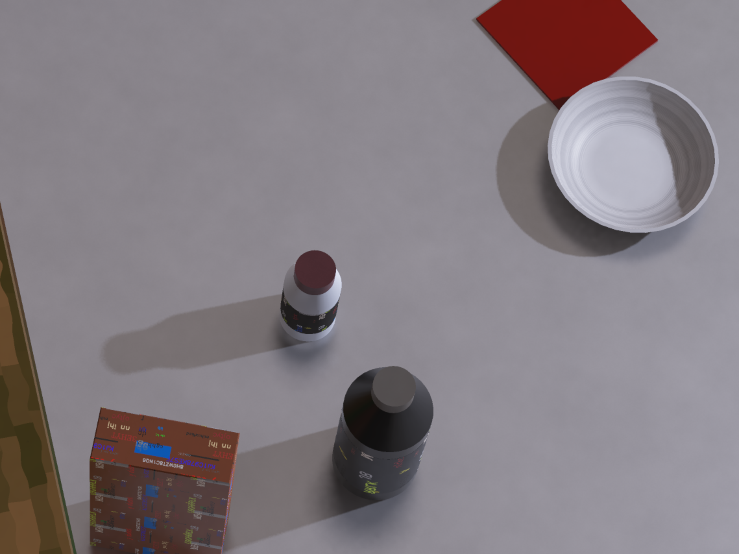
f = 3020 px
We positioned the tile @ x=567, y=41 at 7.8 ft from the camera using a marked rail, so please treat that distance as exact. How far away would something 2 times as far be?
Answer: 15.6 ft
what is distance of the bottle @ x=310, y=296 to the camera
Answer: ~7.2 ft
